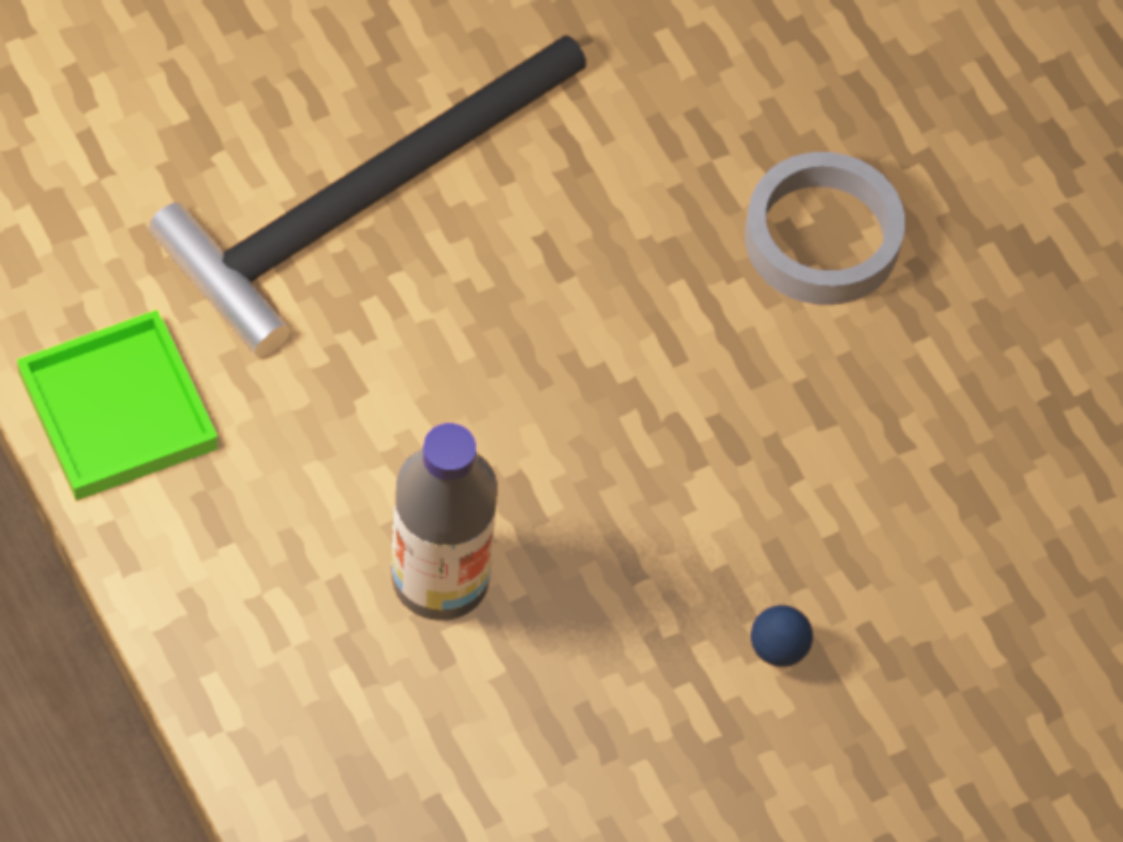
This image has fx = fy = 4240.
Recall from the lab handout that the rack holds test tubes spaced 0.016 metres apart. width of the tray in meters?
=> approximately 0.1 metres
